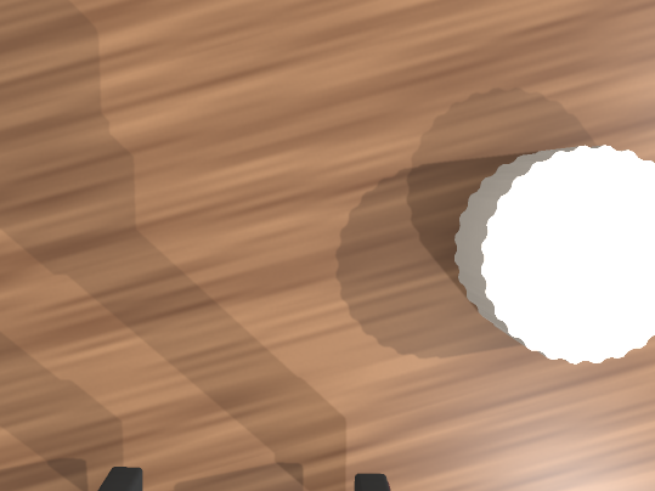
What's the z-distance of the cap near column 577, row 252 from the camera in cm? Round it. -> ~11 centimeters
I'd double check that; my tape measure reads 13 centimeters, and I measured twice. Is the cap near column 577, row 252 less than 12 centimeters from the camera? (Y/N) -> N
